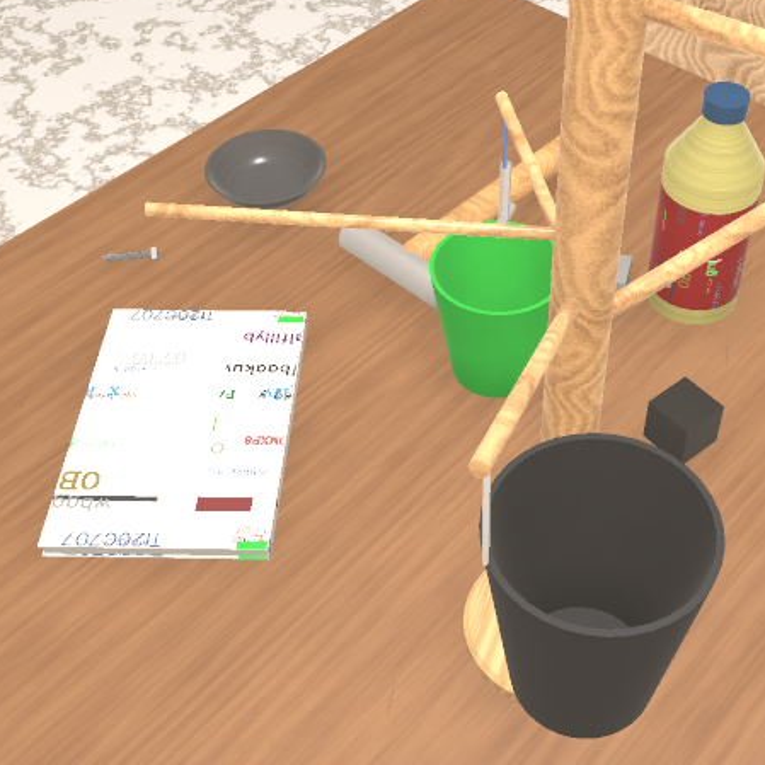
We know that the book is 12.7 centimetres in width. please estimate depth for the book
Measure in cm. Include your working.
Physical size ~ 12.7 cm (as stated)
Edges: (78, 419), (287, 452)
Apparent size = sqrt((287 - 78)**2 + (452 - 419)**2) = 212 px
Focal length ~ 1180 px
Distance from the camera = focal length * physical size / apparent size = 1180 * 12.7 / 212 = 70.7 cm
